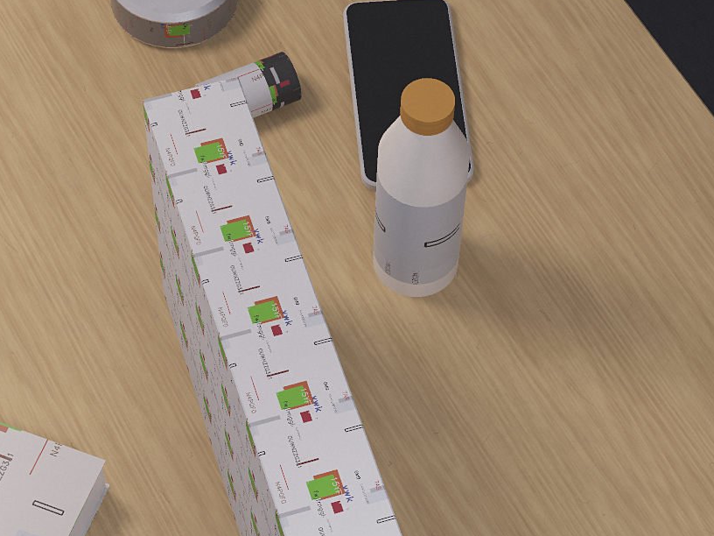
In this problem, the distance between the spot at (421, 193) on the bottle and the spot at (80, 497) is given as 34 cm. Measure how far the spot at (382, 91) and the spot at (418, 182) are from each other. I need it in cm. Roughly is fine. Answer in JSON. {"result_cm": 25}
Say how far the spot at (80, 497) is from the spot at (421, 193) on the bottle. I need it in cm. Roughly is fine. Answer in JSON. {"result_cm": 34}
